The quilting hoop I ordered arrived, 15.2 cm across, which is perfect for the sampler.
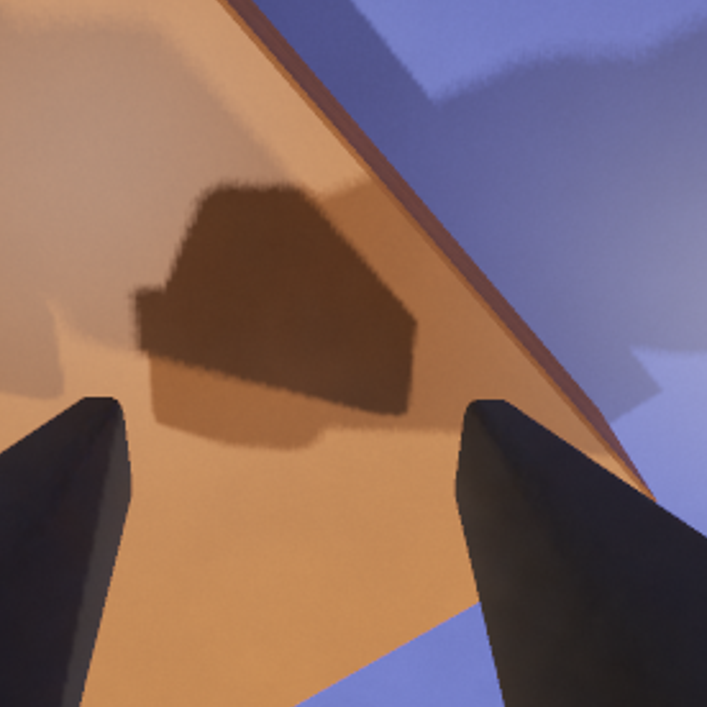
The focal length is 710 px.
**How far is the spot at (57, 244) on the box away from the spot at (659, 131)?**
~10.3 cm

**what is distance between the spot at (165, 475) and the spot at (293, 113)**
~6.4 cm

